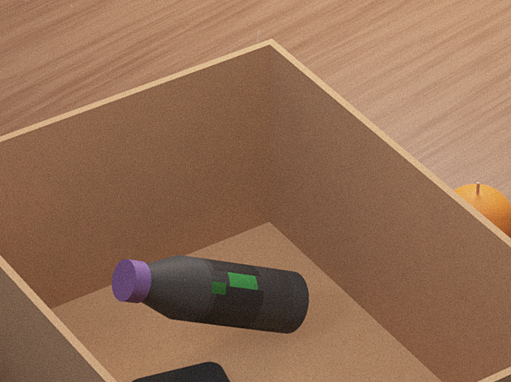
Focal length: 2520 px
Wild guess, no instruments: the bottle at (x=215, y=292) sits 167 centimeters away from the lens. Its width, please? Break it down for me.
Depth ≈ 180.0 cm
Edges: (205, 323), (214, 260)
Span in pixels = √((214 − 205)² + (323 − 260)²) = 64 px
Physical span = depth × span in pixels ÷ focal length = 180.0 × 64 ÷ 2520 = 4.6 cm
